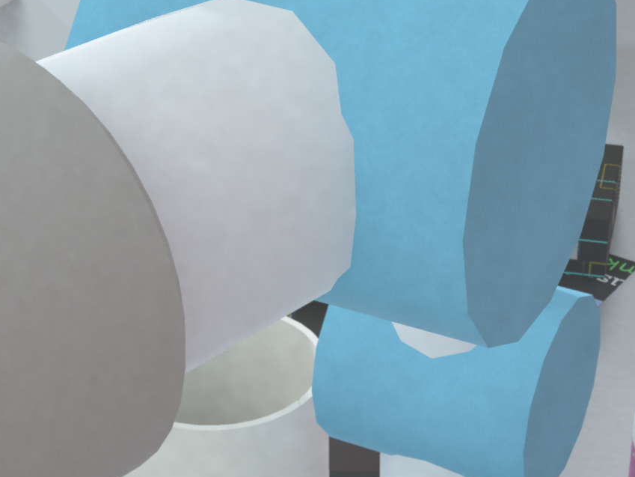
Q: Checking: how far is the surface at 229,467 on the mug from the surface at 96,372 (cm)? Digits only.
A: 41.6
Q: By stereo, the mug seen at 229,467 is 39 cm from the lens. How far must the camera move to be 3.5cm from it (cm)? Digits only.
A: 35.5
